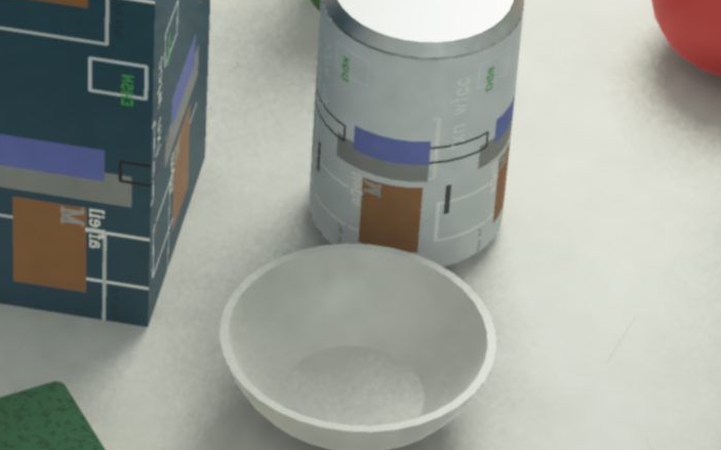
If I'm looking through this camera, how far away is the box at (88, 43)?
4.2 ft.
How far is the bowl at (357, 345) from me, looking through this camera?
4.4 ft.
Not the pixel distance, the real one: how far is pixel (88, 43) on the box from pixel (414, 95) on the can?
0.4 ft.
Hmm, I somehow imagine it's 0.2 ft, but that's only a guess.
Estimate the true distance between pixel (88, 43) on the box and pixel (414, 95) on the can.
0.4 ft.
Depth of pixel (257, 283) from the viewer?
4.3 ft.
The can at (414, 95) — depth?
4.3 ft.
